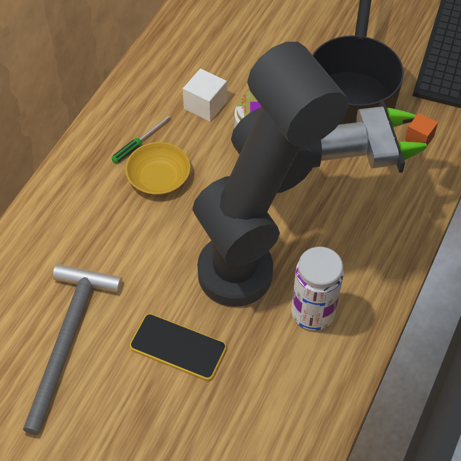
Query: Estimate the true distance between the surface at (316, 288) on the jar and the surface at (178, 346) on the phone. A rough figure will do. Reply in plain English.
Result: My estimate is 25 centimetres.
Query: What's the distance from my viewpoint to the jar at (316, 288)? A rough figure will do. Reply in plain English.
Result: Looks like 134 centimetres.
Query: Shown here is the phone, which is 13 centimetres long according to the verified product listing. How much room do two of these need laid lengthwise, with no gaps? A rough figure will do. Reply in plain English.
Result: That would be 26 centimetres.
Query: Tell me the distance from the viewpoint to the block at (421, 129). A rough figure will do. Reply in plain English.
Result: Depth: 131 centimetres.
